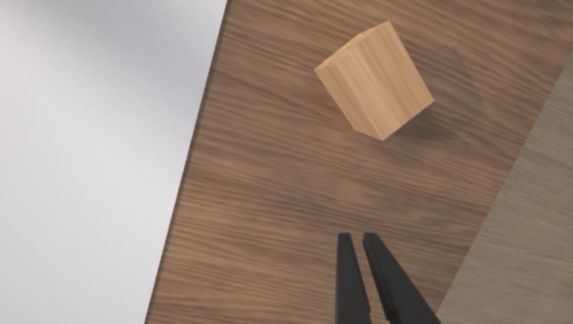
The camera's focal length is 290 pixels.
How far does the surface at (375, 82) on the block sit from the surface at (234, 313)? 231 millimeters
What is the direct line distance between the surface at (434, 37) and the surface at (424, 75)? 29 millimeters
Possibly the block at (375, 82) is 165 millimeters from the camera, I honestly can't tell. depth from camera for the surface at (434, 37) 226 millimeters
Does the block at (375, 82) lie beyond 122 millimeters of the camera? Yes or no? Yes
